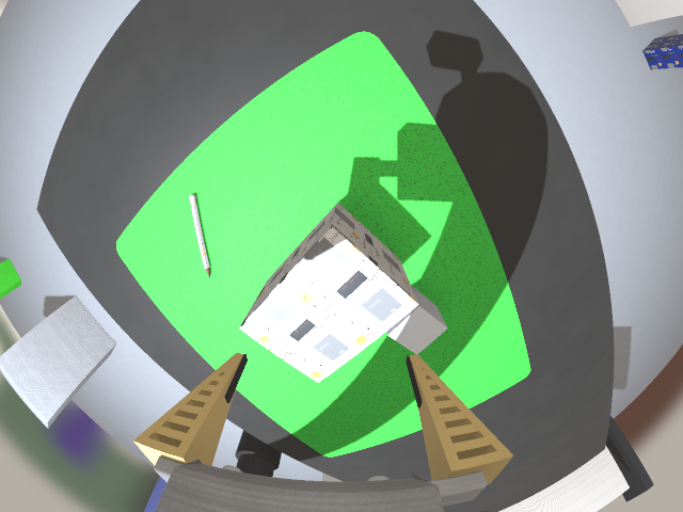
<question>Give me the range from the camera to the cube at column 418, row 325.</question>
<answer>0.251 meters</answer>
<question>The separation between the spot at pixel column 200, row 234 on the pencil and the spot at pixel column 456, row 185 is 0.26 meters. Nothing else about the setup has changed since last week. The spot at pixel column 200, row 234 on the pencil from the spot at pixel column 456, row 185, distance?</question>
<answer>0.26 meters</answer>
